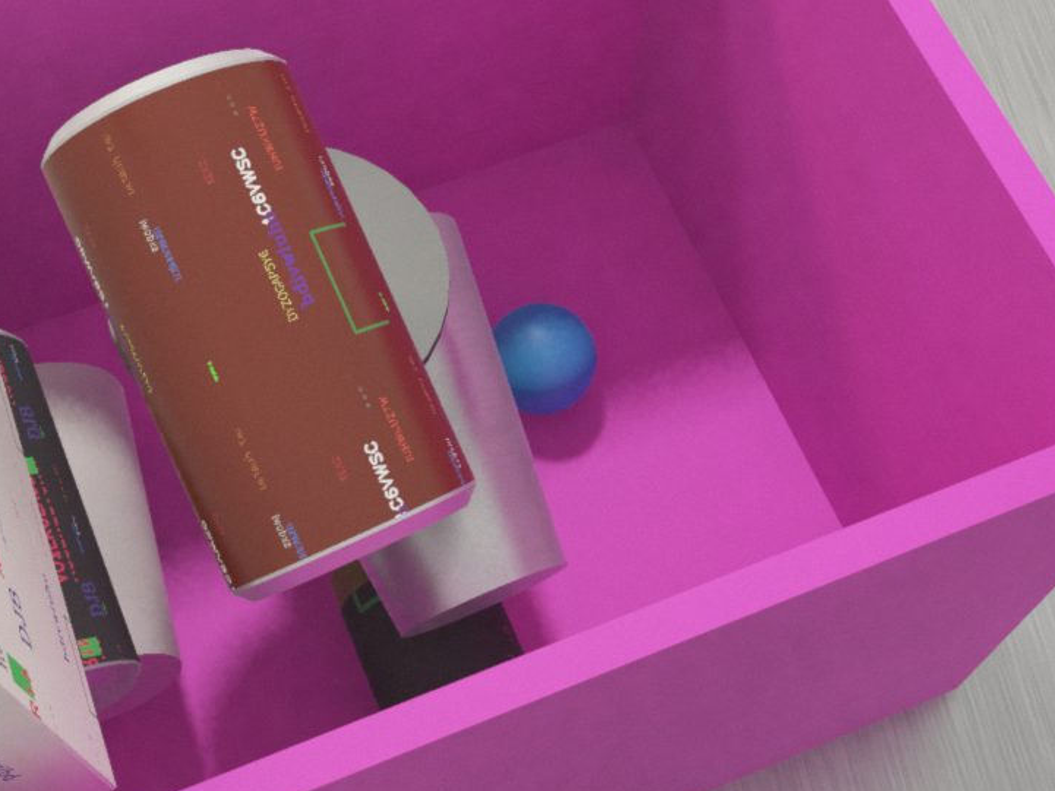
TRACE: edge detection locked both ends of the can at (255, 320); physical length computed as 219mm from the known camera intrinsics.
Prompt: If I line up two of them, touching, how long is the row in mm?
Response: 438mm

